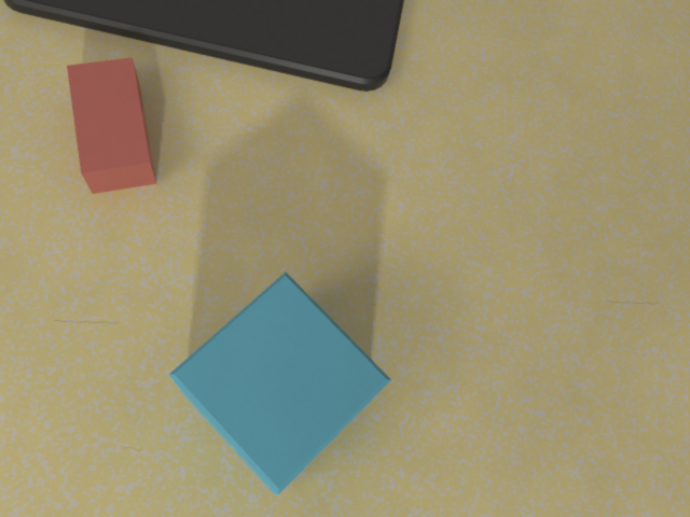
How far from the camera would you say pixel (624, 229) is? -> 10.5in
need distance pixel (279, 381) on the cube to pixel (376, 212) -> 3.6in
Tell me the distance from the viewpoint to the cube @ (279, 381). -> 7.3in
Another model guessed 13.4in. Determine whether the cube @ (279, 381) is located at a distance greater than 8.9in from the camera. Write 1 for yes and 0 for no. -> 0
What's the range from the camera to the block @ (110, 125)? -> 9.2in
